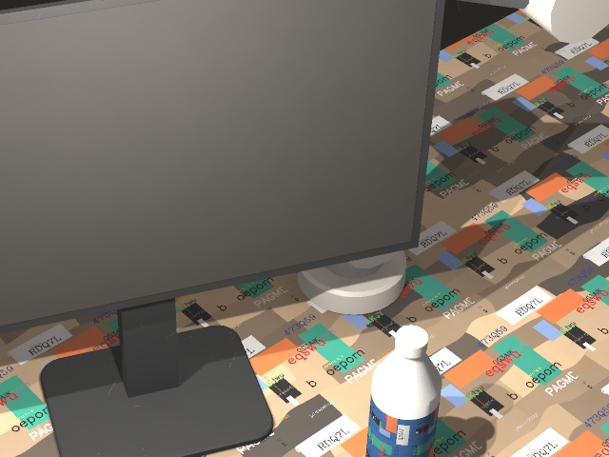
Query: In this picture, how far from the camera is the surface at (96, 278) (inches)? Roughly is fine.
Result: About 53 in.
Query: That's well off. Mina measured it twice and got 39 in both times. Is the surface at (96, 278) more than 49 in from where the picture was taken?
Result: No.
